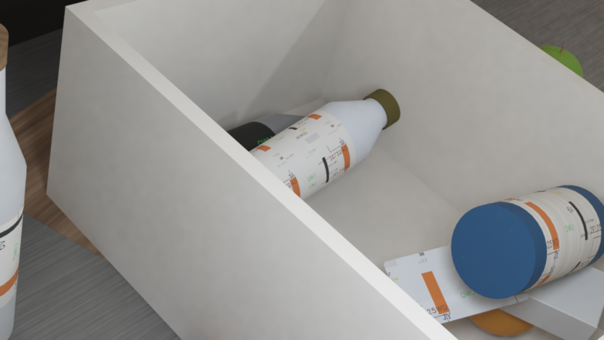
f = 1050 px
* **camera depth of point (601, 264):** 80.6 cm.
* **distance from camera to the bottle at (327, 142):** 77.1 cm.
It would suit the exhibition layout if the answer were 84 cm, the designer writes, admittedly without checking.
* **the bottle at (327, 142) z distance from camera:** 77.1 cm.
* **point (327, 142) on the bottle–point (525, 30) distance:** 48.4 cm.
